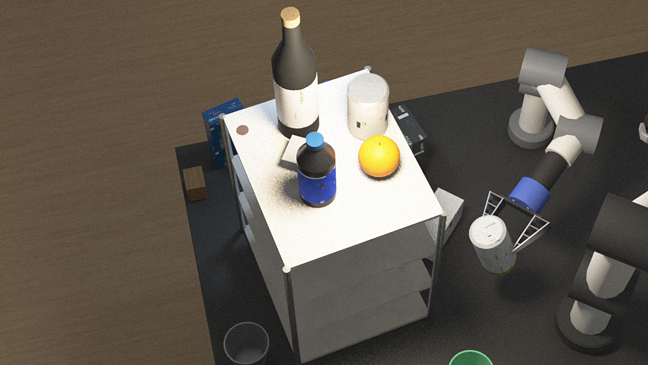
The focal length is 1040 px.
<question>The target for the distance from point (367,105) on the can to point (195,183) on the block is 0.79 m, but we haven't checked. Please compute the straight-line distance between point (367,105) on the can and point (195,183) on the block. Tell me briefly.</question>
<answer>Around 0.62 m, point to point.</answer>
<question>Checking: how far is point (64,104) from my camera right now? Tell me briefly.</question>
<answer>3.66 m from the camera.</answer>
